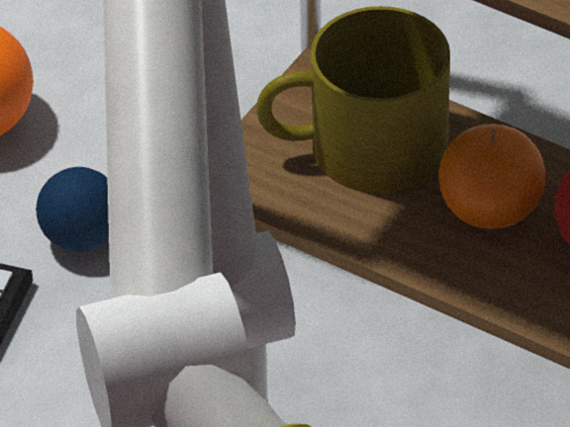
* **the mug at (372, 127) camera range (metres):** 2.14
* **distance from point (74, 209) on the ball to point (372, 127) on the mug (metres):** 0.2
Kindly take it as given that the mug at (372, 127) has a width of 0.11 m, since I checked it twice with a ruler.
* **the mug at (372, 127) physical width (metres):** 0.11
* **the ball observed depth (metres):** 2.04
